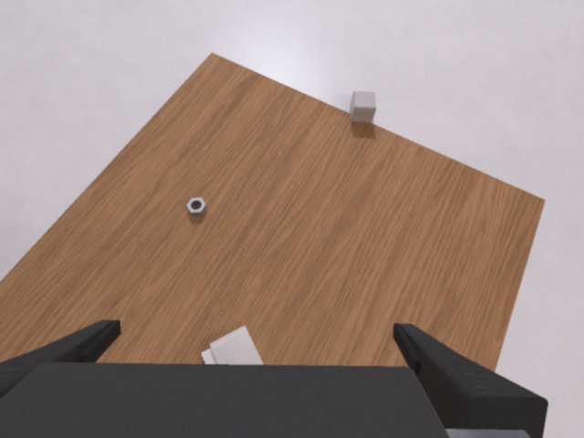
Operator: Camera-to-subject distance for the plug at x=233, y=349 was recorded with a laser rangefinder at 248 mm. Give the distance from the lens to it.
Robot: 248 mm
